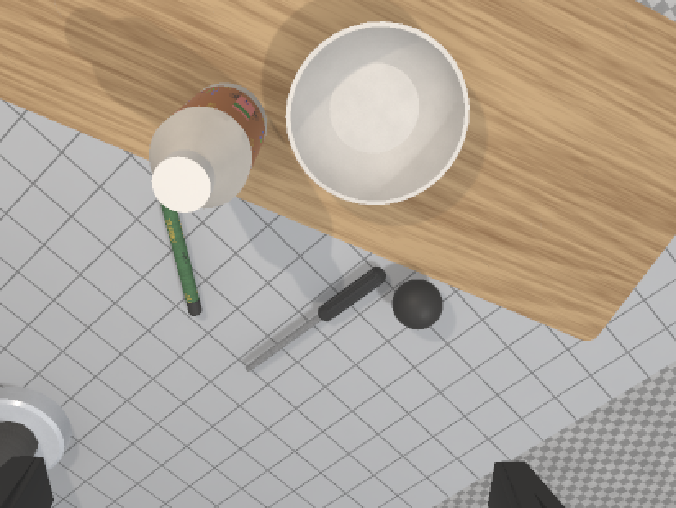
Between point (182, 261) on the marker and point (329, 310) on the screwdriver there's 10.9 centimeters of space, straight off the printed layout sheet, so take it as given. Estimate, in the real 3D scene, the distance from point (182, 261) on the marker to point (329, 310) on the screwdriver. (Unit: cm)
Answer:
10.9 centimeters
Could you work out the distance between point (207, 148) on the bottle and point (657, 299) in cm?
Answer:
34.1 centimeters
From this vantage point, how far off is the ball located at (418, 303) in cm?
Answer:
38.9 centimeters from the camera.
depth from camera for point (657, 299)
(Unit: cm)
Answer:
42.6 centimeters.
